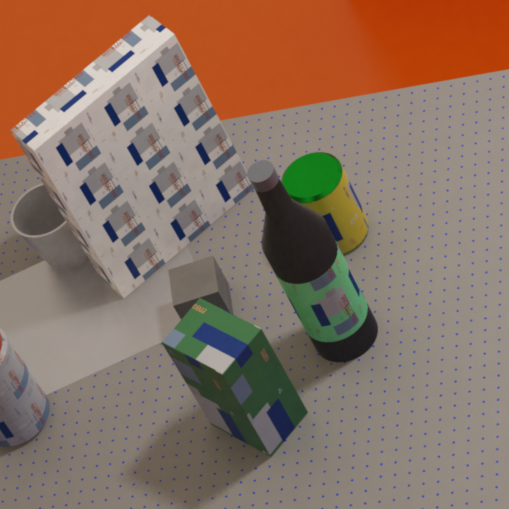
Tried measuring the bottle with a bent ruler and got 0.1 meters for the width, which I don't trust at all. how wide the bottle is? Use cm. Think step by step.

Depth ≈ 305.6 cm
Edges: (276, 275), (337, 244)
Size in pixels = √((337 − 276)² + (275 − 244)²) = 68 px
Focal length ≈ 2800 px
Real size = depth × size in pixels / focal length = 305.6 × 68 / 2800 = 7.4 cm
